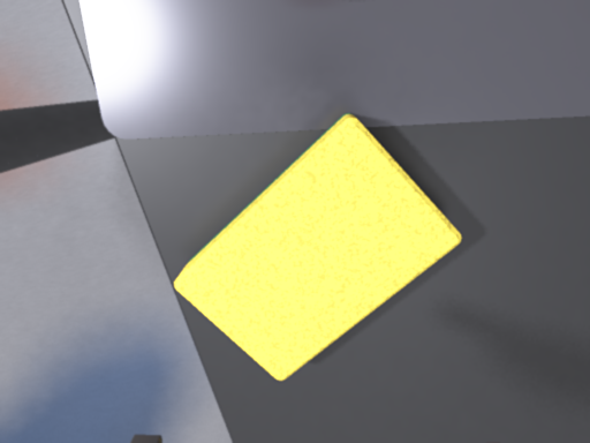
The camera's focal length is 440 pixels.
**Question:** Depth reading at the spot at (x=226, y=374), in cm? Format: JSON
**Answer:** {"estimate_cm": 24.8}

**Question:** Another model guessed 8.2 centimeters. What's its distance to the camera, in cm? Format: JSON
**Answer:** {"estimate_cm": 24.8}

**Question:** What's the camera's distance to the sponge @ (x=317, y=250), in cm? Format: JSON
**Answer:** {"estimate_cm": 19.3}

